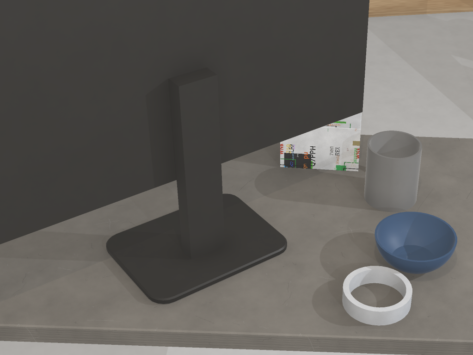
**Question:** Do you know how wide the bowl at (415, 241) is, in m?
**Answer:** 0.113 m

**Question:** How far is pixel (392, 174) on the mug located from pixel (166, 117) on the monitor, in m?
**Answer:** 0.366 m

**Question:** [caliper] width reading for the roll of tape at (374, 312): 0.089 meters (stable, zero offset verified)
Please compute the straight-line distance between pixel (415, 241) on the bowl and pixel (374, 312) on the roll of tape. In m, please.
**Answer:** 0.181 m

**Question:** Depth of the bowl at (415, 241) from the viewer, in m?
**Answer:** 1.249 m

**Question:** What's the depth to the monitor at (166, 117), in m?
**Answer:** 1.09 m

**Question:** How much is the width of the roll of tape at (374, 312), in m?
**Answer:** 0.089 m

